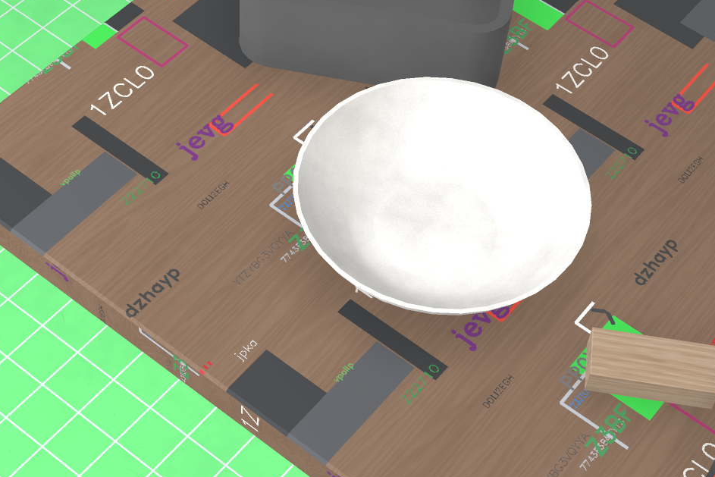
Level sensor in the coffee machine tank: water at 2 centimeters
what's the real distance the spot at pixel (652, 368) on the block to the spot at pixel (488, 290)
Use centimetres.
10.9
